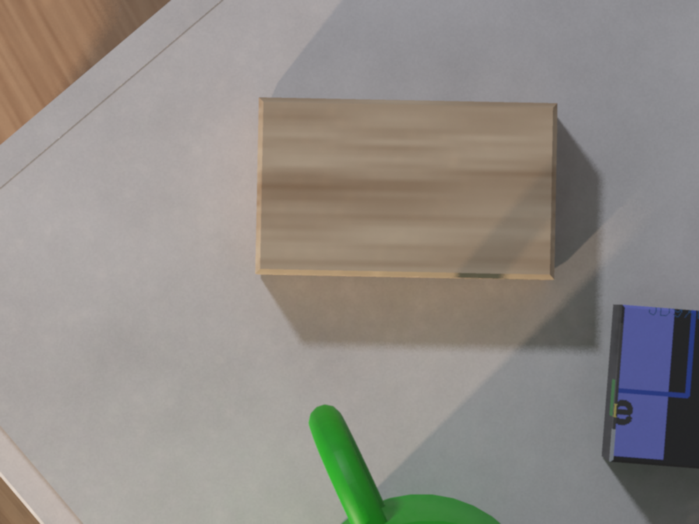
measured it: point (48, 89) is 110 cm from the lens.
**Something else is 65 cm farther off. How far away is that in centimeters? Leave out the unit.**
175

